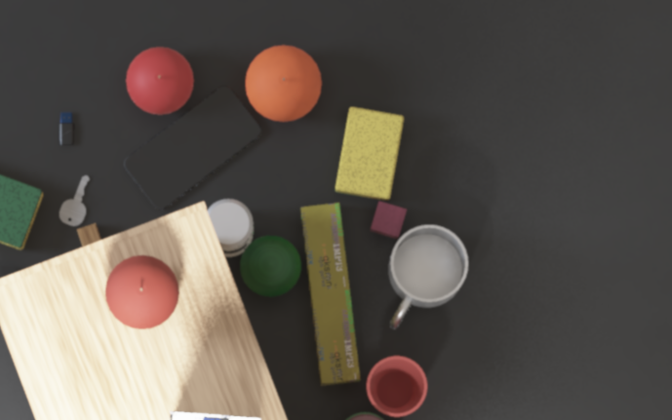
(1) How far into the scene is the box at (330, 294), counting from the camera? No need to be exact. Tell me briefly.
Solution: Approximately 5.7m.
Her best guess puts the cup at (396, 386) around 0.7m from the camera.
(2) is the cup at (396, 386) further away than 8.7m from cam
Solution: no
